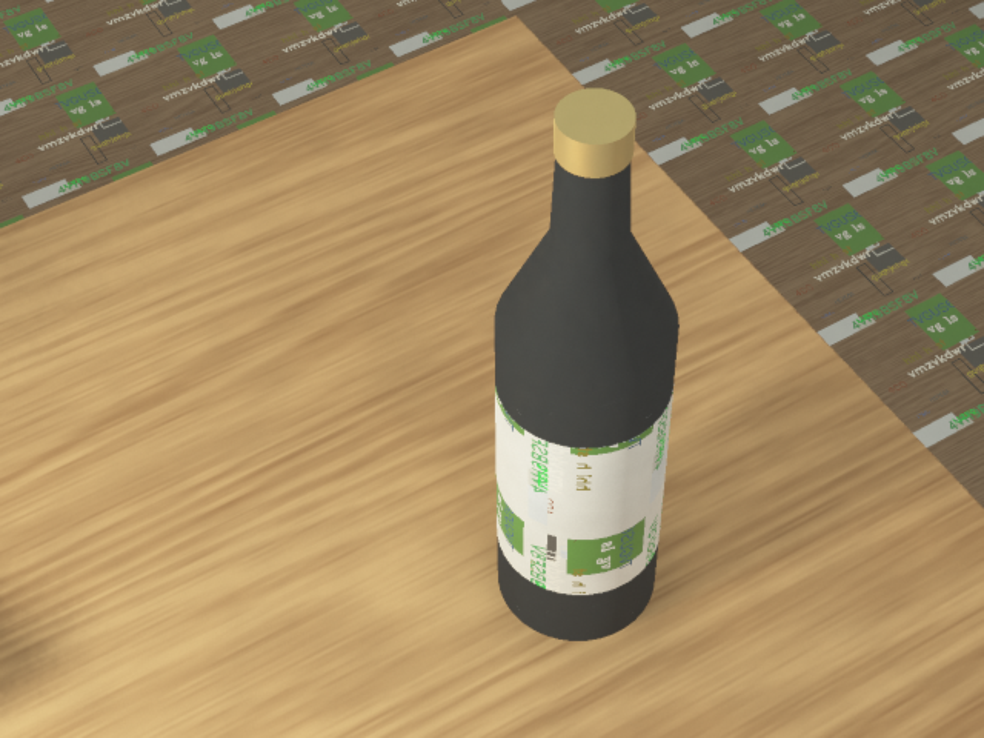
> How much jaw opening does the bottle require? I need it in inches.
Looks like 2.9 inches.
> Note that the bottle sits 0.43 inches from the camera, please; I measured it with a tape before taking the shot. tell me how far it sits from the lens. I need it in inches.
0.43 inches can't be right. It looks like about 31.1 inches.
